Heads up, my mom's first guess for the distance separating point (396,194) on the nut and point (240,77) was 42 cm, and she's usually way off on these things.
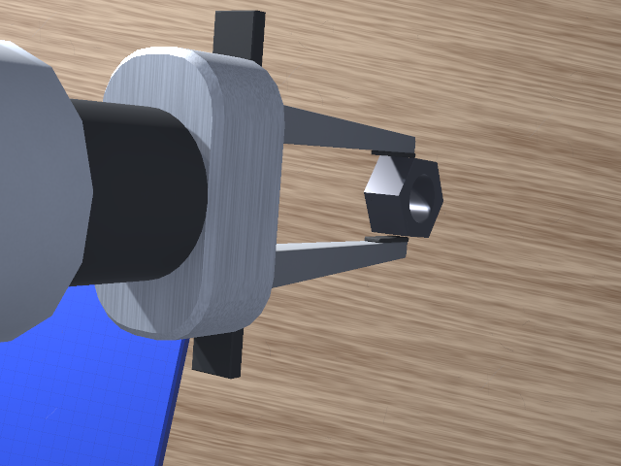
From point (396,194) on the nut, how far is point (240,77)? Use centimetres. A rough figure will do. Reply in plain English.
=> About 12 cm, straight-line.
